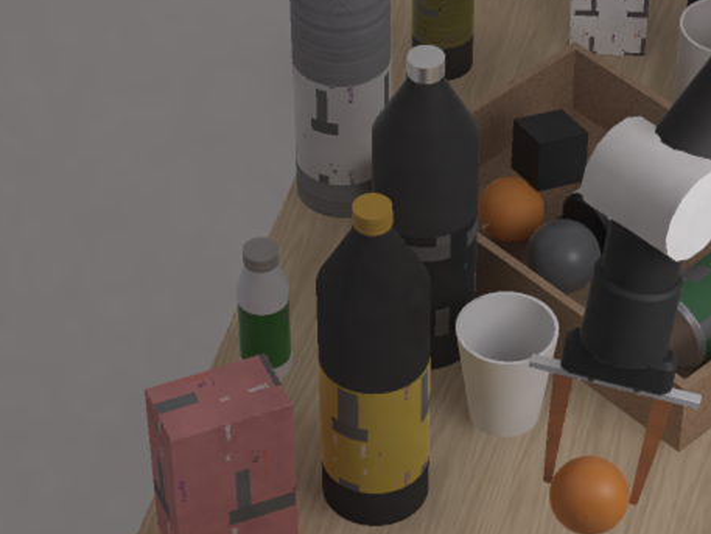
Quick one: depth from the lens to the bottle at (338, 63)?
230 cm
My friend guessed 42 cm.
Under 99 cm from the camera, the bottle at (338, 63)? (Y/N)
N
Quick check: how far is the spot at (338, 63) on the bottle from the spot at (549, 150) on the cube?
21 cm
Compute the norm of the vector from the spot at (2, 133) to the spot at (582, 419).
177 cm
